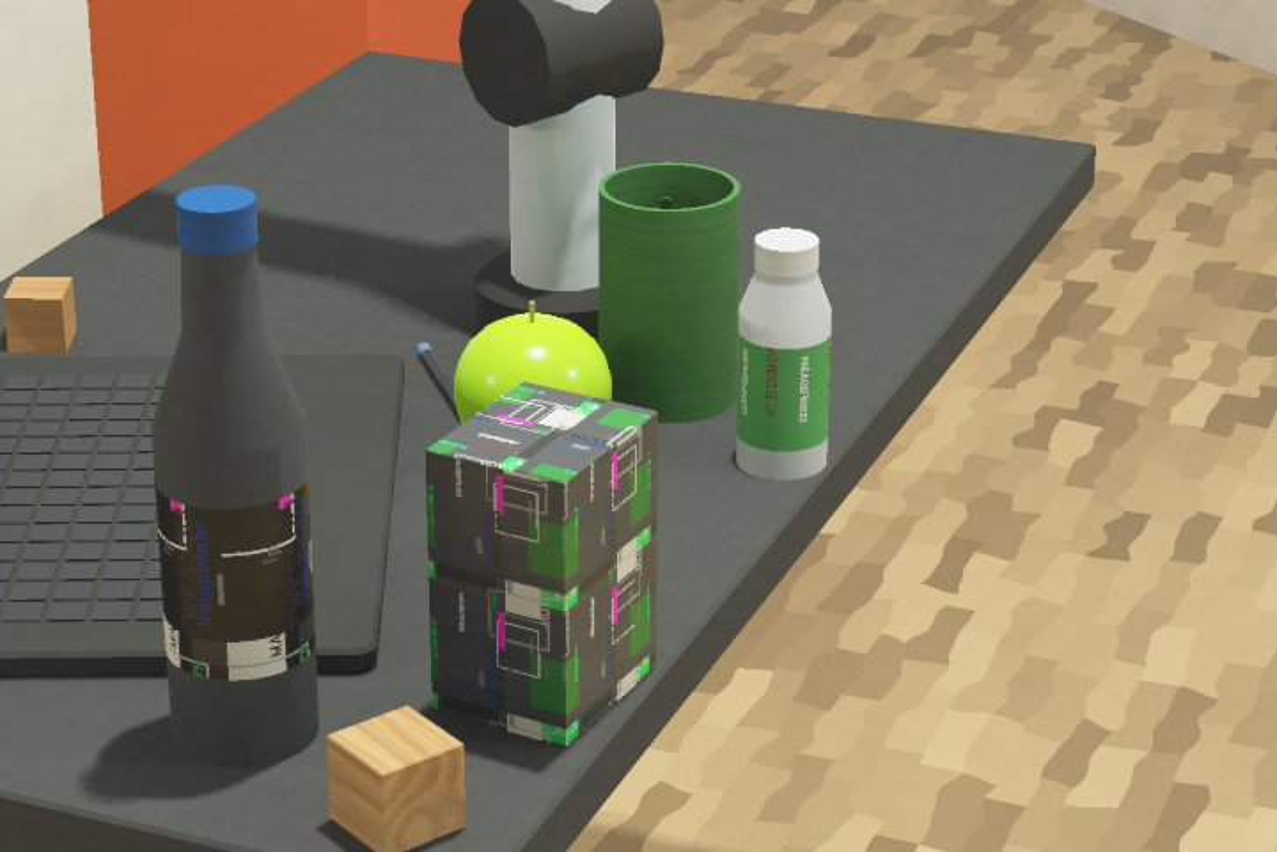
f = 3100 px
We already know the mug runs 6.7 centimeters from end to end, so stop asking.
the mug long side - 6.7 centimeters
